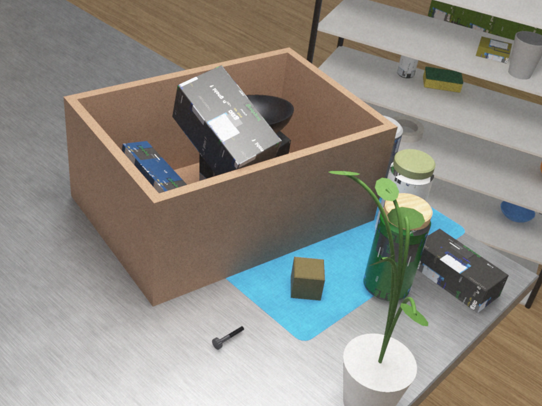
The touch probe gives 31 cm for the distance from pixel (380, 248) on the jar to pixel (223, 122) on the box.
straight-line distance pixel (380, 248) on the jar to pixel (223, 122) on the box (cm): 31
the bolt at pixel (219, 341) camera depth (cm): 107.1
